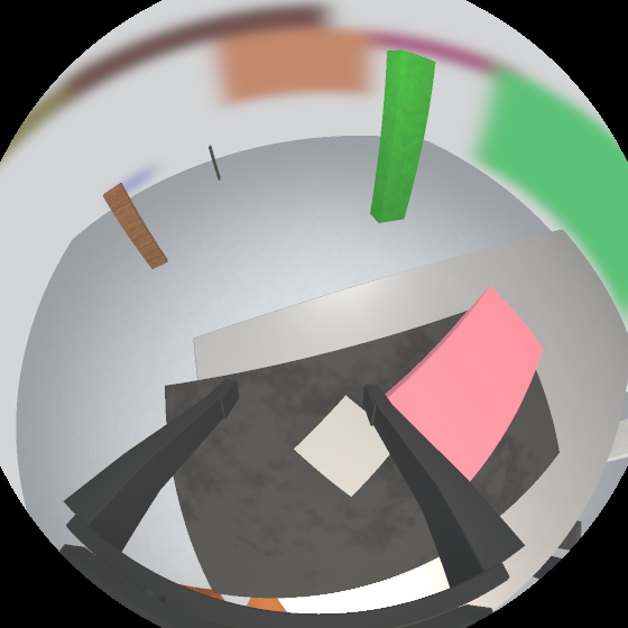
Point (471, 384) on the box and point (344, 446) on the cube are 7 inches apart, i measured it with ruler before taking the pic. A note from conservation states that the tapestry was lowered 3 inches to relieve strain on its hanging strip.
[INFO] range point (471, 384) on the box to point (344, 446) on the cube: 7 inches
